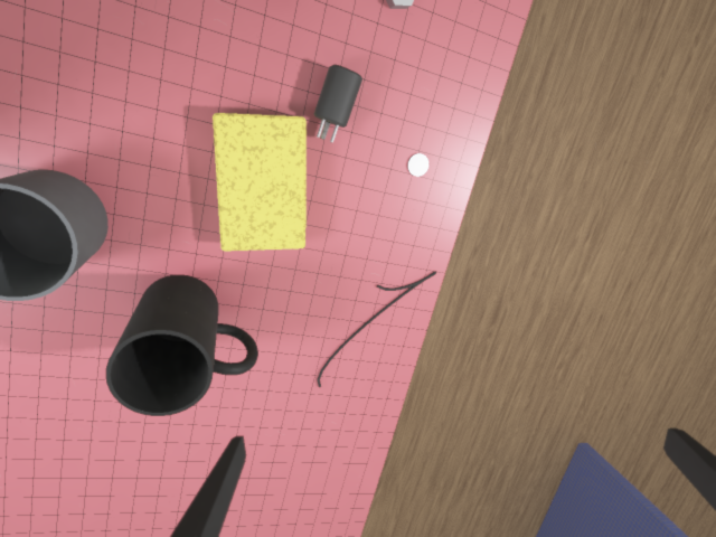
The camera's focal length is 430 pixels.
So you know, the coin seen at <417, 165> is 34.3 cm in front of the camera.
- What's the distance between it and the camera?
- 34.3 cm
